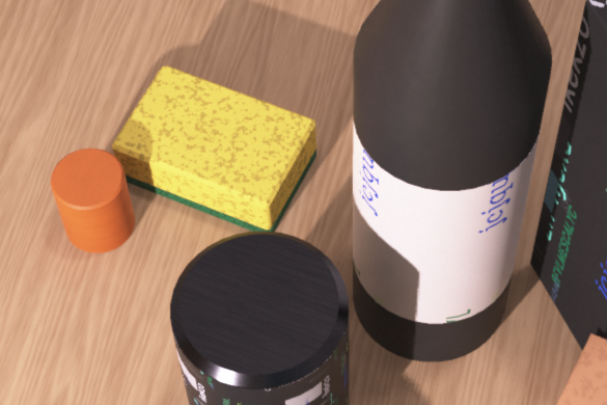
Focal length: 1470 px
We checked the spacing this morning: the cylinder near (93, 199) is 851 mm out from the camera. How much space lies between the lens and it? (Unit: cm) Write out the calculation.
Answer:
Distance from the camera = 85.1 cm (given)
There's nothing to calculate: the depth is 85.1 cm.
